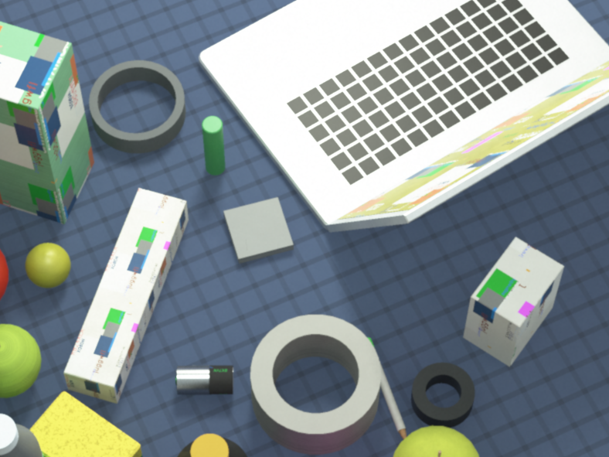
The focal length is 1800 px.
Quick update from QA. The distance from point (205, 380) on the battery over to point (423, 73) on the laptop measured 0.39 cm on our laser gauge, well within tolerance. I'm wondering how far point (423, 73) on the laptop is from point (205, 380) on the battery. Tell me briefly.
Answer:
Roughly 0.39 m. The 0.39 cm figure must have the wrong number or unit.
